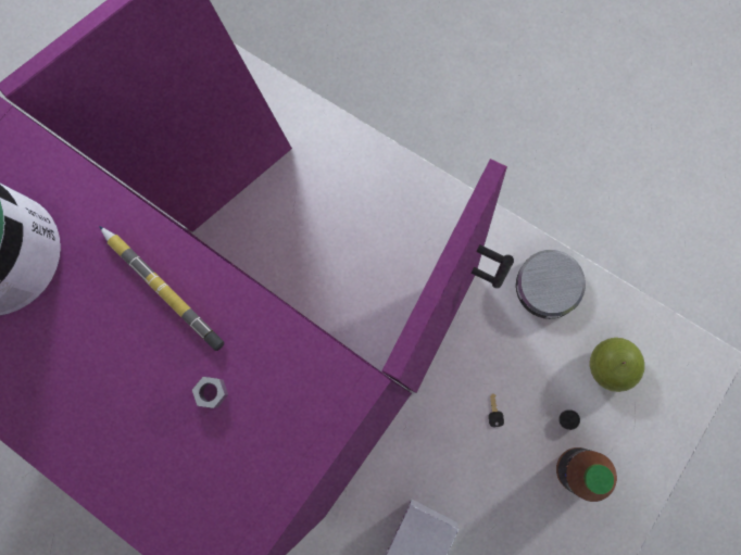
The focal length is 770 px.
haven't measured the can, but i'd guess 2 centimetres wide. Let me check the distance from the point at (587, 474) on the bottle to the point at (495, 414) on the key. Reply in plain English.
Close to 16.5 centimetres.
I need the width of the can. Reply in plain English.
Probably around 8.5 centimetres.
